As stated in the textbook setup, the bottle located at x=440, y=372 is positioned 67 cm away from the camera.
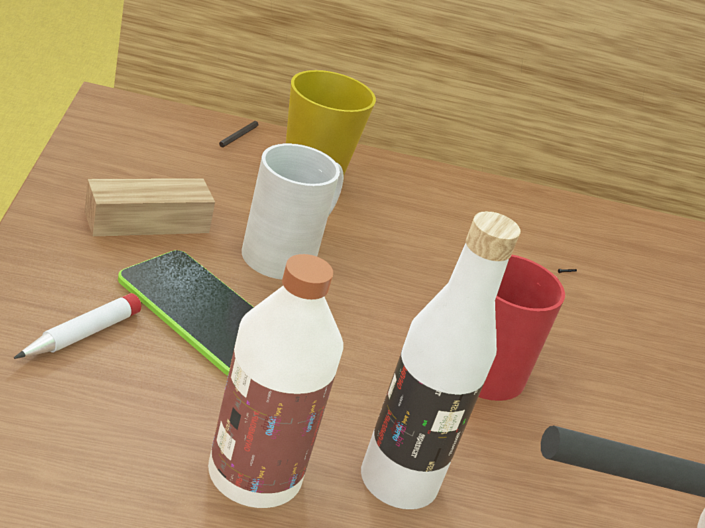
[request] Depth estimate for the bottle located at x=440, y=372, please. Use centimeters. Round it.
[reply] 67 cm
